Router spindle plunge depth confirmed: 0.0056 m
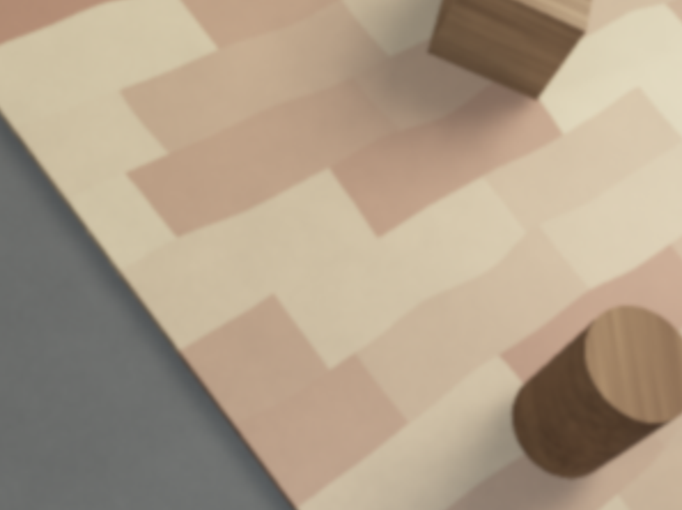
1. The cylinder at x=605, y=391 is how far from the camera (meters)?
Approximately 0.21 m.
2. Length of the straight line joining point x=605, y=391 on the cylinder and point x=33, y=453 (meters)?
Approximately 0.111 m.
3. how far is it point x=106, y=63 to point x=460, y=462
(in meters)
Approximately 0.12 m.
